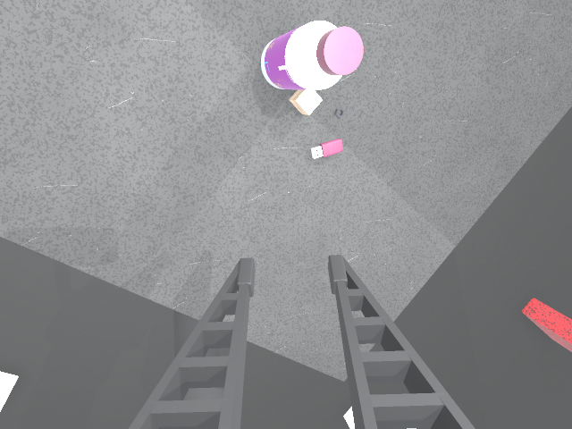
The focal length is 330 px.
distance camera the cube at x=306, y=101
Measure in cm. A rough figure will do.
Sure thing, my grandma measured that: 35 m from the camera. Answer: Roughly 35 centimeters. The 35 m figure must have the wrong number or unit.
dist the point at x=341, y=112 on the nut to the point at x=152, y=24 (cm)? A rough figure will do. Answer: Around 21 centimeters, point to point.
